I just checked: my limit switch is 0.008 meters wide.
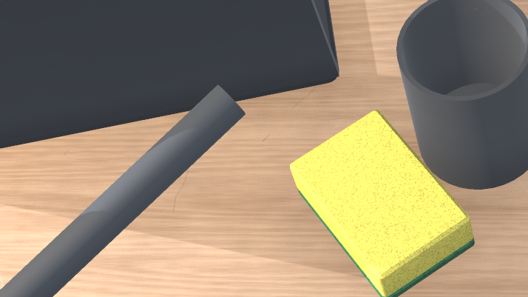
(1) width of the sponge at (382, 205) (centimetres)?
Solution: 6.6 cm
